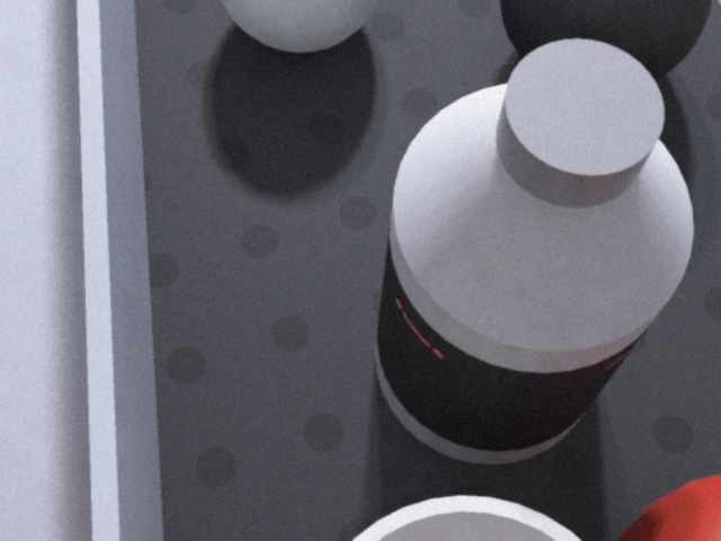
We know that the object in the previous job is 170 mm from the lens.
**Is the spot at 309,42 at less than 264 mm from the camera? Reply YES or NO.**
NO.

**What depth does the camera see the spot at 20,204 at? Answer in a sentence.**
Its depth is about 348 mm.

